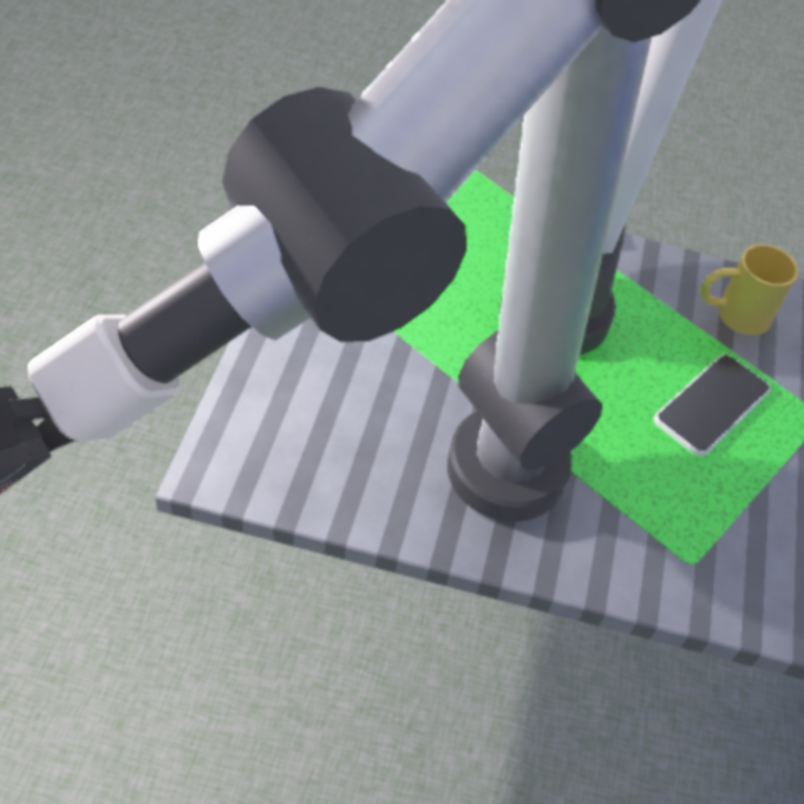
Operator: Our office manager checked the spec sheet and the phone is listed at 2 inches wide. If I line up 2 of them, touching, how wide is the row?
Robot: 4 inches
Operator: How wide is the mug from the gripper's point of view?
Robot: 2.3 inches
